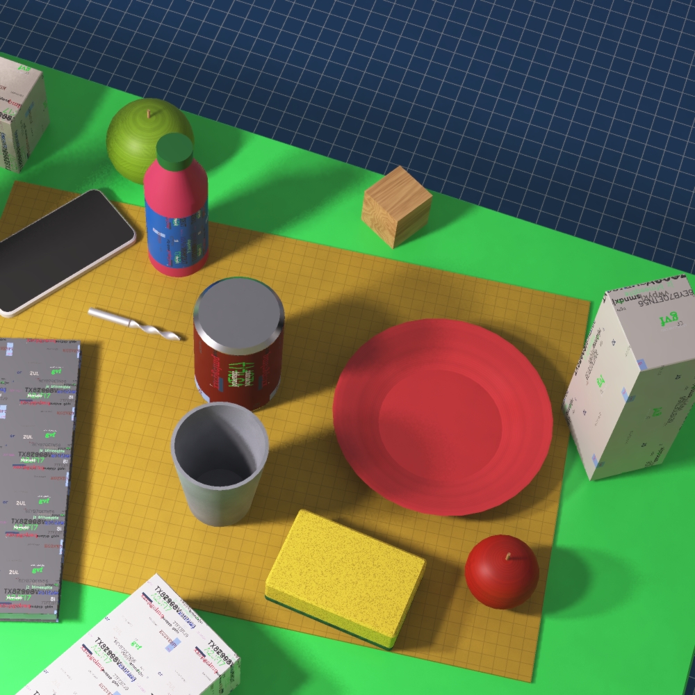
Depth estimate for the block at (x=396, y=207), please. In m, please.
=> About 1.5 meters
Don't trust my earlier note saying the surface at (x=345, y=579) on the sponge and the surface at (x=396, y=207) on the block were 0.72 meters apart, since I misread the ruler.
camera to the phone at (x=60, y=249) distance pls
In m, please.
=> About 1.5 meters
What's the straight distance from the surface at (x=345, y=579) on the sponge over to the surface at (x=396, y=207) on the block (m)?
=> About 0.35 meters
